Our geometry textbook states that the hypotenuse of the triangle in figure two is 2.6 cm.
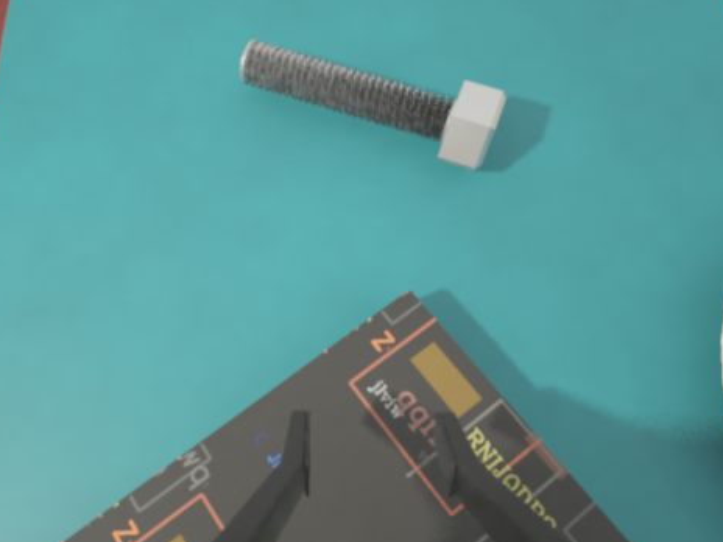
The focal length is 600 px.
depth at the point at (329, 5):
29.8 cm
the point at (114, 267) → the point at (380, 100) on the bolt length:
12.9 cm
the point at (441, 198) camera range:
25.8 cm
